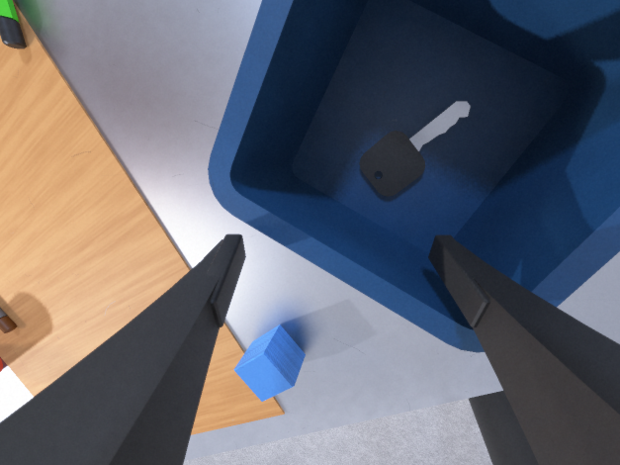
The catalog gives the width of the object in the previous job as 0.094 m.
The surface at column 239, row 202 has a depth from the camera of 0.081 m.
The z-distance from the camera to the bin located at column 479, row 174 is 0.117 m.
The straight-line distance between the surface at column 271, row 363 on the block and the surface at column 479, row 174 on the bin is 0.147 m.
